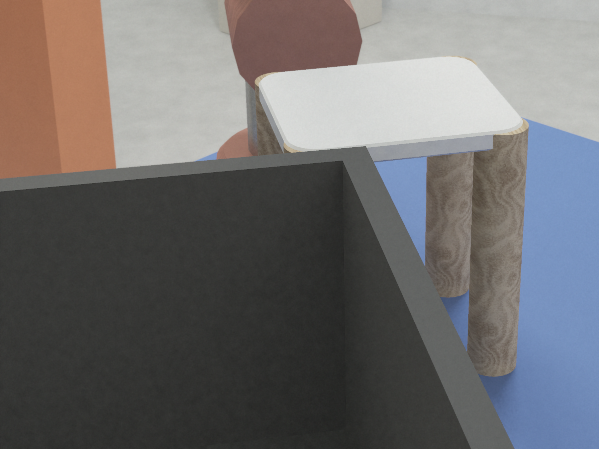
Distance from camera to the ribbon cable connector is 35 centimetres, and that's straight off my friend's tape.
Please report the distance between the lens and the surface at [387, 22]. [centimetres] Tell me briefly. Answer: 329.2 centimetres, roughly.
